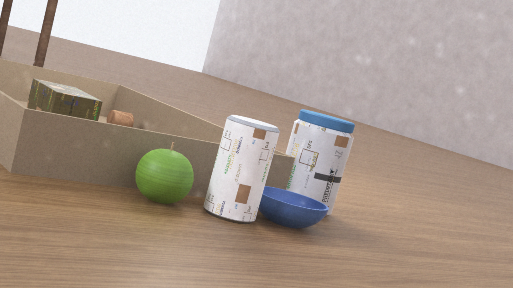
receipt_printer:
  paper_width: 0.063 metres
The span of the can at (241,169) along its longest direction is 0.125 metres.
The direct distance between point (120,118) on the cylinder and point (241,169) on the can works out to 0.545 metres.
